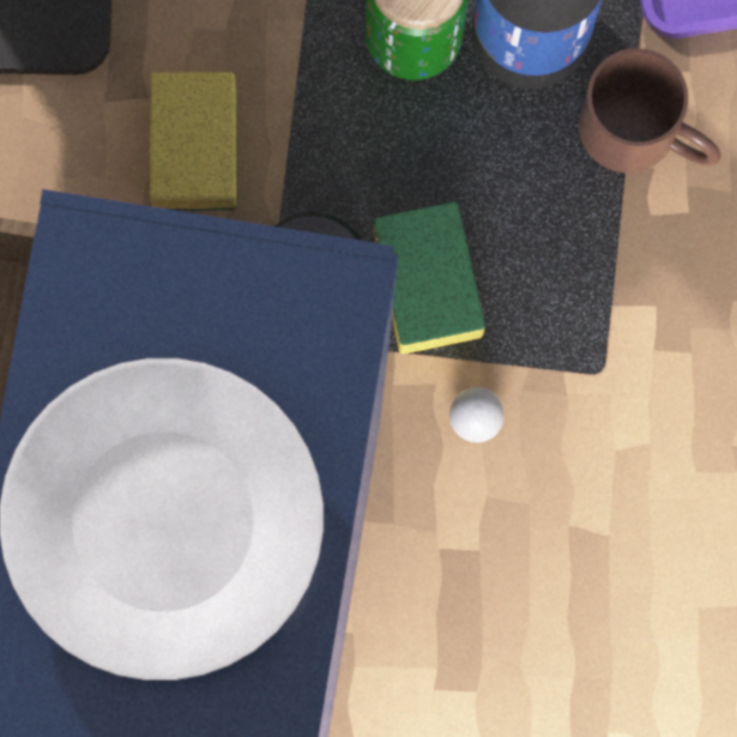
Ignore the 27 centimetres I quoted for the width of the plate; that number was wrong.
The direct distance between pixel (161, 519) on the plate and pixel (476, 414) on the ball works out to 61 centimetres.
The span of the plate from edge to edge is 17 centimetres.
